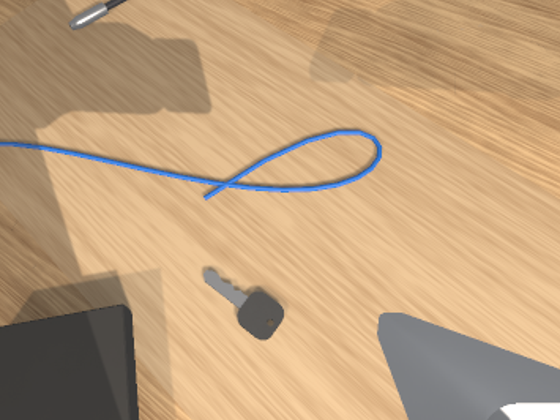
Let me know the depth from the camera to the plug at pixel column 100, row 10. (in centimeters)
37 cm.
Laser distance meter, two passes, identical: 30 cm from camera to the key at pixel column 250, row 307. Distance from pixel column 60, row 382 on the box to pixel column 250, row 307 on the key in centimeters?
12 cm.
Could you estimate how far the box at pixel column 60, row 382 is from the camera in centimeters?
26 cm.
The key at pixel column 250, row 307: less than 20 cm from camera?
No.
